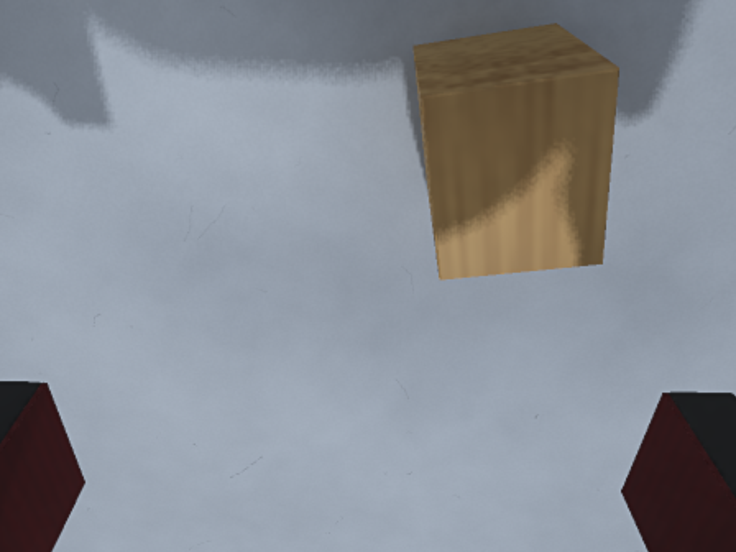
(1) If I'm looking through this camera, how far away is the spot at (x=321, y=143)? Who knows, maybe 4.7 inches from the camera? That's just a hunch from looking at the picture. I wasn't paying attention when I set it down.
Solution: 5 inches
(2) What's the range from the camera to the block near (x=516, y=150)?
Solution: 3.4 inches
